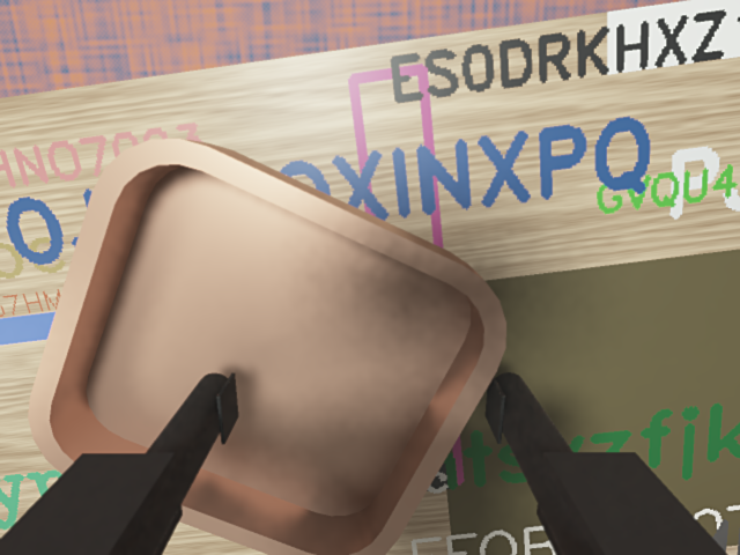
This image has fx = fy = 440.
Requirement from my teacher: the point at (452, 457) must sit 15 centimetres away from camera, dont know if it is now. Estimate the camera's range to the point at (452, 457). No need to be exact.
16 centimetres
